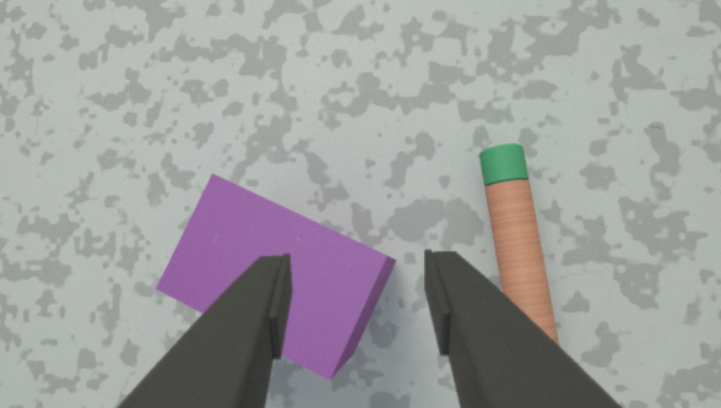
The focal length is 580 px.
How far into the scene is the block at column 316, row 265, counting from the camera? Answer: 7.3 in
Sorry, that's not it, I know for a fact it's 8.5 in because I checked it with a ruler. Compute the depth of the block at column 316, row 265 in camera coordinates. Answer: 8.5 in
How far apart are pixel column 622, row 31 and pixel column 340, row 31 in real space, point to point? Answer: 5.5 in
